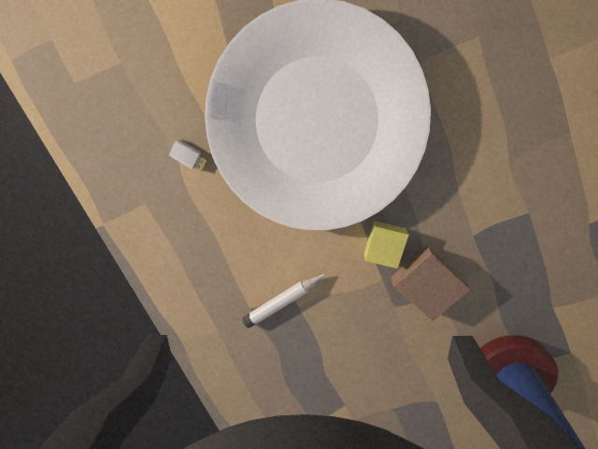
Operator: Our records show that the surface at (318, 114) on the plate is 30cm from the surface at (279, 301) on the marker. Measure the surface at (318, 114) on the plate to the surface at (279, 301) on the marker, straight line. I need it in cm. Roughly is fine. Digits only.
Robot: 30
